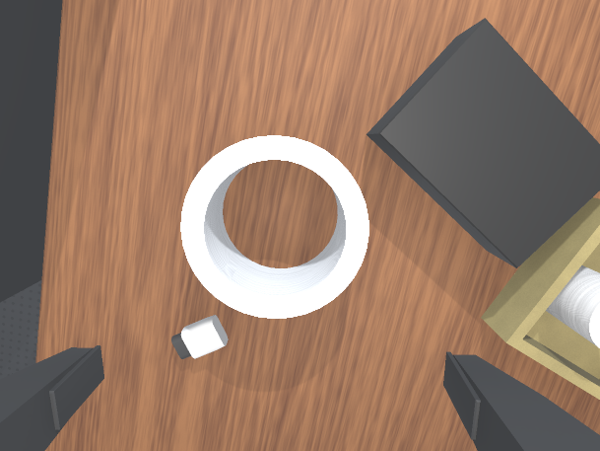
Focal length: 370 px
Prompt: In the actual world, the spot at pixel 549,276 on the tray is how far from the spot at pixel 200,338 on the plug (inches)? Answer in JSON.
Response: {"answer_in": 8.9}

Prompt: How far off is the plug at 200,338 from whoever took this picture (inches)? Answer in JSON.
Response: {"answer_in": 9.8}

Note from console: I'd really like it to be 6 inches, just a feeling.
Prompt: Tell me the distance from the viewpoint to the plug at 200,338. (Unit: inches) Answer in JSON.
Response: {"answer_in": 9.8}

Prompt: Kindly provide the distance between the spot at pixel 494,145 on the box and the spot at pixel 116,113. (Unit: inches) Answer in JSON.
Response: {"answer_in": 8.8}

